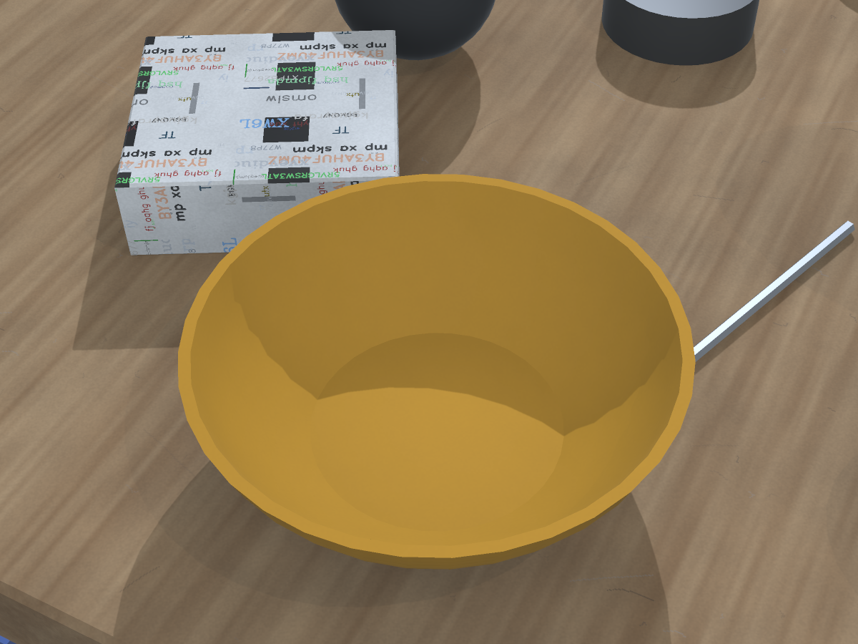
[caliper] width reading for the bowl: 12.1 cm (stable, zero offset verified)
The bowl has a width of 12.1 cm.
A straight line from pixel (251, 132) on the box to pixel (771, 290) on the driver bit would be 15.7 cm long.
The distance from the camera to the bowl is 35.3 cm.
